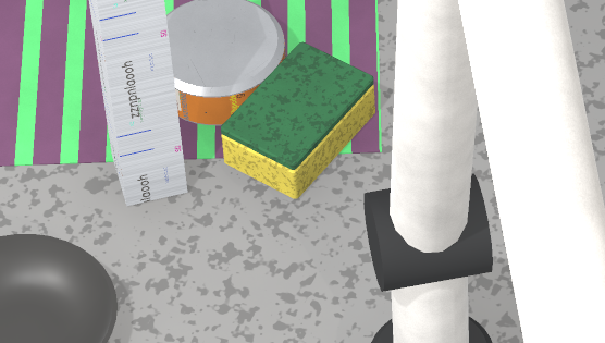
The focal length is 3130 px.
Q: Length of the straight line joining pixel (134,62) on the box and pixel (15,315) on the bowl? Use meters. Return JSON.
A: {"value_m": 0.17}
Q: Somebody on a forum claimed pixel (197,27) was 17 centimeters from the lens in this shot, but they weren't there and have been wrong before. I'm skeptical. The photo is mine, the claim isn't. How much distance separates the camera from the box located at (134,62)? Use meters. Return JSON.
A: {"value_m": 1.82}
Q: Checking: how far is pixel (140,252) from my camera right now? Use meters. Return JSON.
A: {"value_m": 1.89}
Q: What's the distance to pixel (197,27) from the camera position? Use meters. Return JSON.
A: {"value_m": 1.95}
